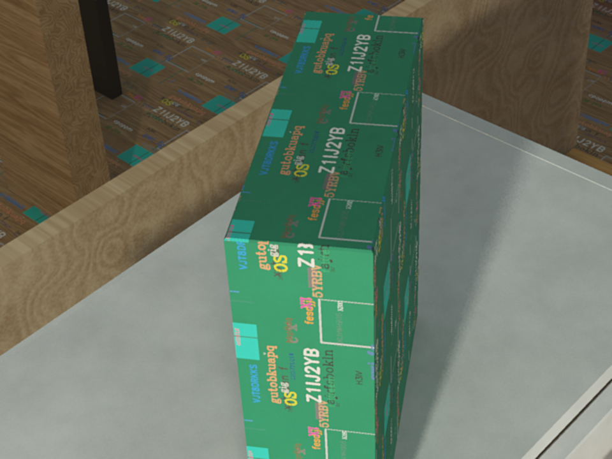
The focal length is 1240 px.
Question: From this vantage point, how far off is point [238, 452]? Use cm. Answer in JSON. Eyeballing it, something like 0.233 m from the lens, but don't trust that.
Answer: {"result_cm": 63.2}

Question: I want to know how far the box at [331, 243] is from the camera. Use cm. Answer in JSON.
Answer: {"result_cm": 45.7}

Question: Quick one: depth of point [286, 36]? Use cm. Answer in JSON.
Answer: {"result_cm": 320}

